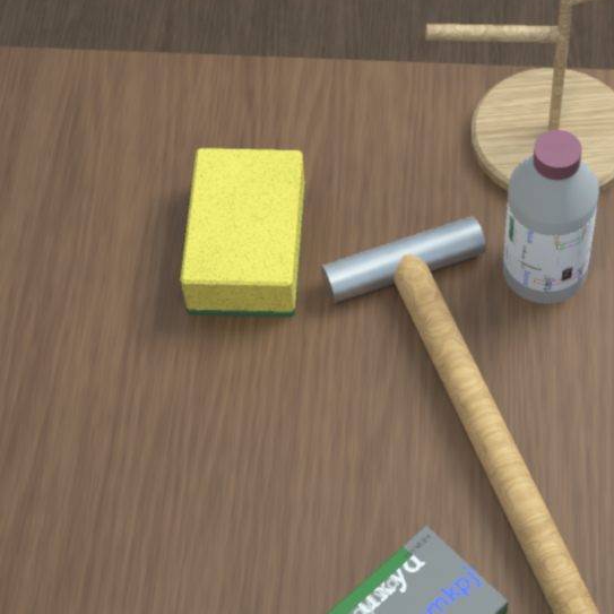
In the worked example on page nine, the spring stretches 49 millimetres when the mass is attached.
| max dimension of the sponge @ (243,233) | 118 millimetres |
